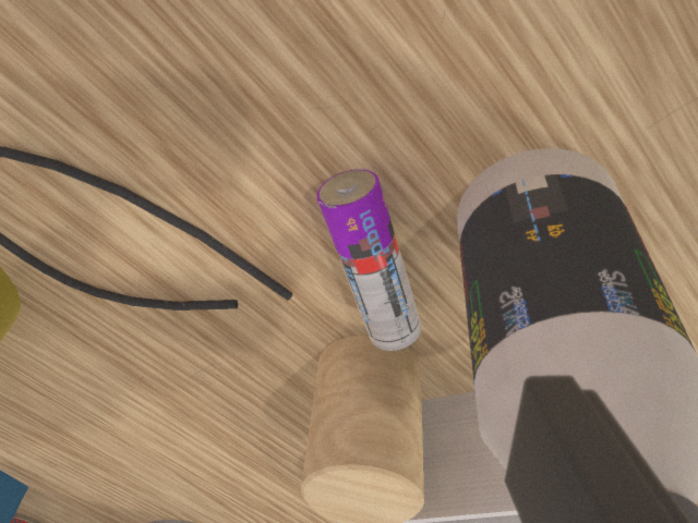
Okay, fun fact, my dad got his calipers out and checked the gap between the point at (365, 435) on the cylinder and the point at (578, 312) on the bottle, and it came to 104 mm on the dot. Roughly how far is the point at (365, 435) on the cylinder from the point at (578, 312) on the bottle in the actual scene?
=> 104 mm
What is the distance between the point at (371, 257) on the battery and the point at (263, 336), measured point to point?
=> 84 mm
